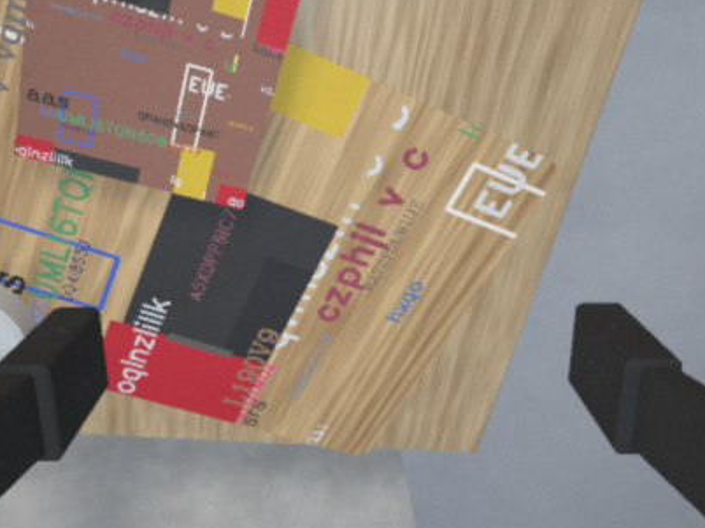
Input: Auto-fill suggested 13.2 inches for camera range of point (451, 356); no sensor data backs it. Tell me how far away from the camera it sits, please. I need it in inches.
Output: 17 inches
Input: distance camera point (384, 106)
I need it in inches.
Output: 12.8 inches
